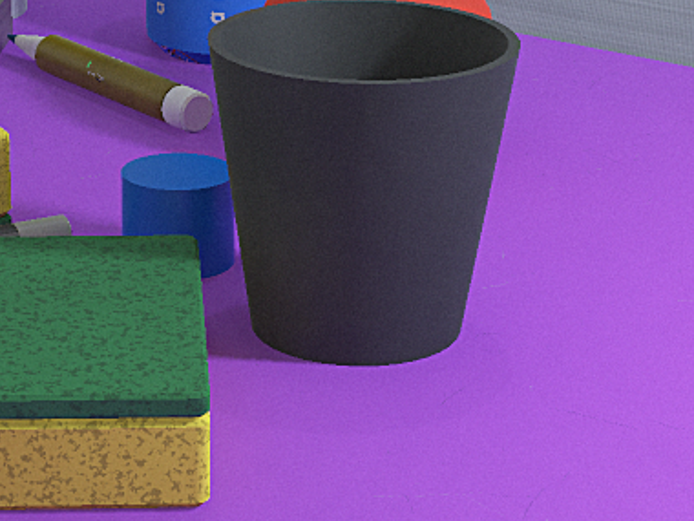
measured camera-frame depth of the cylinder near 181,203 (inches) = 25.7
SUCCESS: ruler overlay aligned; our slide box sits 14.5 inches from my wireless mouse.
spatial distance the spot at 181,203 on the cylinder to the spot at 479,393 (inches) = 4.4
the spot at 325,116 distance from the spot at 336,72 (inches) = 2.9
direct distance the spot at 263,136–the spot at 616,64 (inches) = 12.6
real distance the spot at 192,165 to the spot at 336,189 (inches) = 3.9
